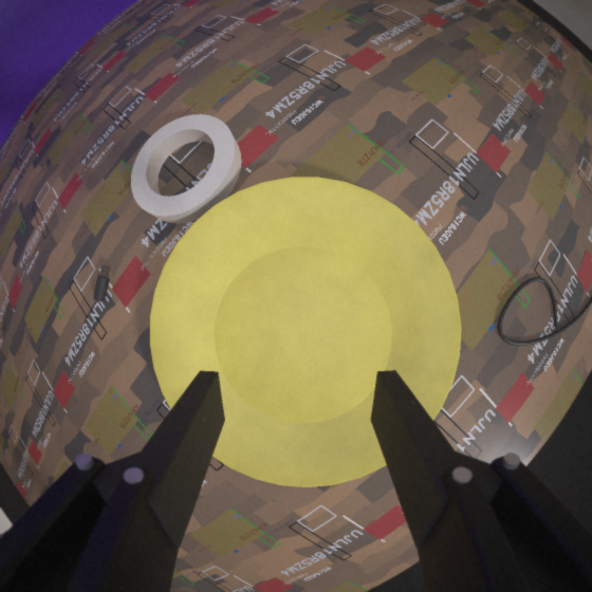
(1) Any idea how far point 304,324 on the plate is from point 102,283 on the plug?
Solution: 215 mm.
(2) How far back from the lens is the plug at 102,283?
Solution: 248 mm.
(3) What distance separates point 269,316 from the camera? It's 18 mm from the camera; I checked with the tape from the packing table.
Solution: About 238 mm, going by the photo. Is 18 mm a typo?
